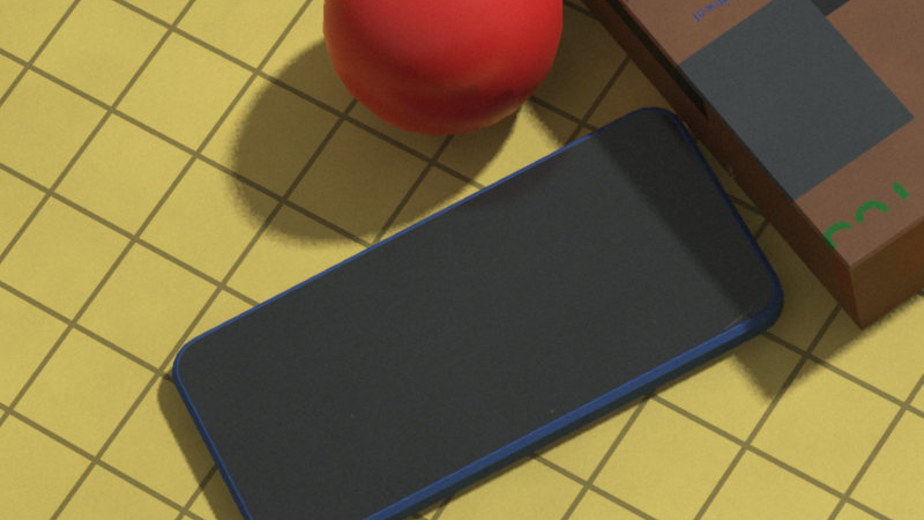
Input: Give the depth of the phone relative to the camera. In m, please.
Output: 1.114
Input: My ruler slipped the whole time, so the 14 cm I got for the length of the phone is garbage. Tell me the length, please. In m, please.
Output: 0.147
